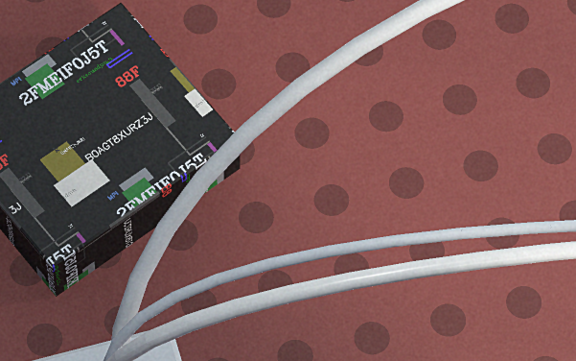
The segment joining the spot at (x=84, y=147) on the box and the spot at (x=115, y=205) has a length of 0.03 m.
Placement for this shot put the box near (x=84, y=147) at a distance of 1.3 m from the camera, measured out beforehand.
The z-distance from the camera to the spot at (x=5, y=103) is 1.31 m.
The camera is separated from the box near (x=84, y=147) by 1.3 m.
